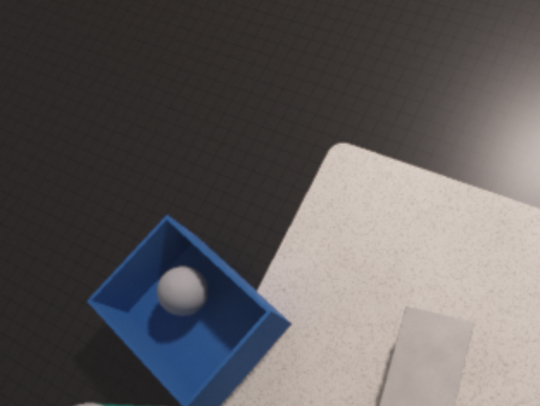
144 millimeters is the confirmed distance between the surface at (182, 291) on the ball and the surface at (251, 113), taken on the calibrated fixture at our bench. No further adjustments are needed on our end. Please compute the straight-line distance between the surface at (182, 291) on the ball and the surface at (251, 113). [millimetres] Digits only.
144
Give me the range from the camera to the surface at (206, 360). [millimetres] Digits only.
318
